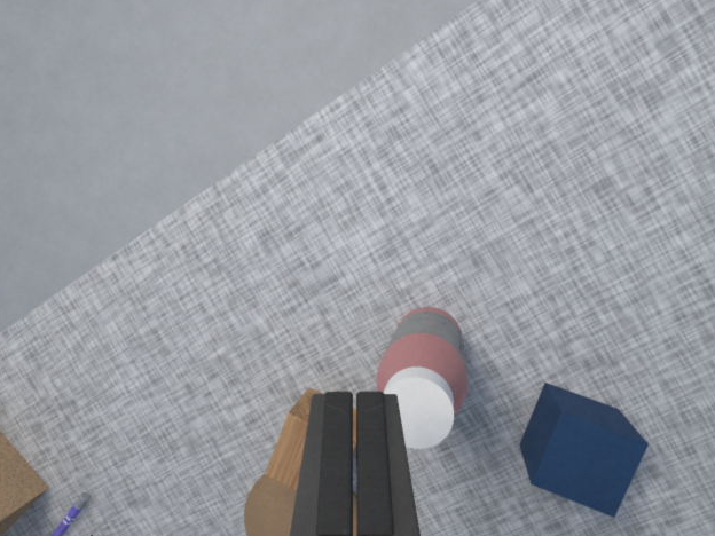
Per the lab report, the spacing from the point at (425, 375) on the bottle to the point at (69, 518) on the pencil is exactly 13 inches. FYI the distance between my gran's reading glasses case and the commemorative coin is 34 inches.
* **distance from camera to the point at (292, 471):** 10.7 inches
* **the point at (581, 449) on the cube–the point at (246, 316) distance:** 8.3 inches
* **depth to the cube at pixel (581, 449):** 9.4 inches
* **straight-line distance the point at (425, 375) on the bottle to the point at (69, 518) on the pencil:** 13 inches
